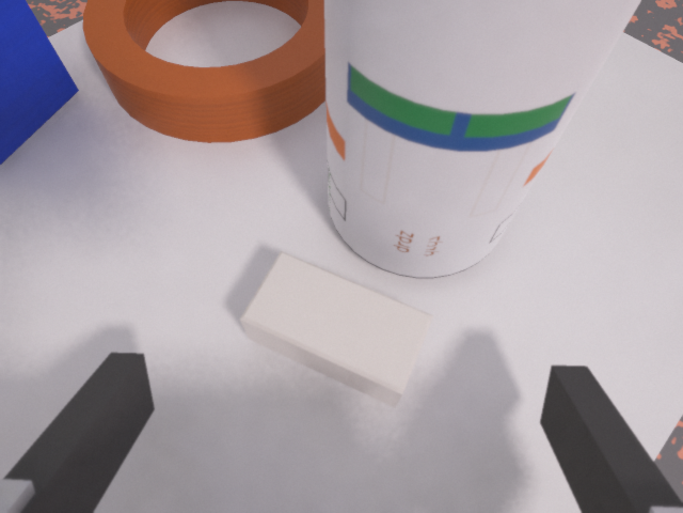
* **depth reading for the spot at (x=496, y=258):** 173 millimeters
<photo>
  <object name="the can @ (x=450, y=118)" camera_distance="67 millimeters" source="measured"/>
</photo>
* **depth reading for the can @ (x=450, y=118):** 67 millimeters
